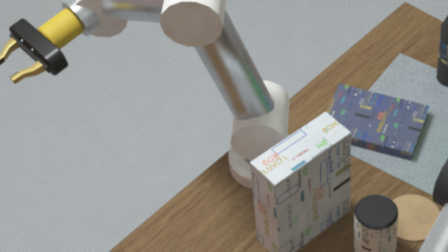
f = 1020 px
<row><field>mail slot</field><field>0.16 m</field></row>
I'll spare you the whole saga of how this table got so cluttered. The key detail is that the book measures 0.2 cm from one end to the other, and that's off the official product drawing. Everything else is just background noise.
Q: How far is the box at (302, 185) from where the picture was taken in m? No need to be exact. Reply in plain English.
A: 1.7 m or so.
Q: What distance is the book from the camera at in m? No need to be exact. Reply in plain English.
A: That's 2 m.
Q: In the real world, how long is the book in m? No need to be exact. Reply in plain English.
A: It looks closer to 0.2 m, so I'd double-check that 0.2 cm.
